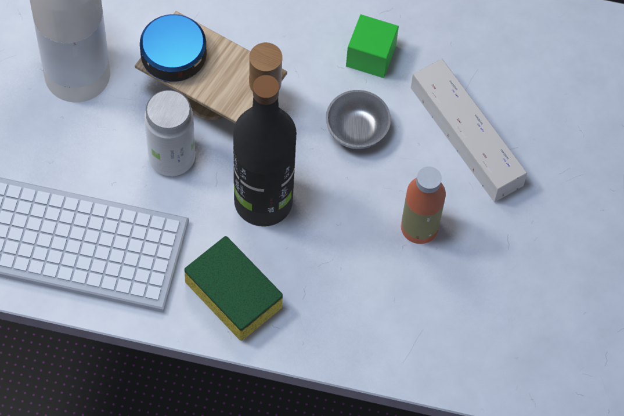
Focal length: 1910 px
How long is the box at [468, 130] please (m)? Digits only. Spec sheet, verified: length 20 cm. 0.2
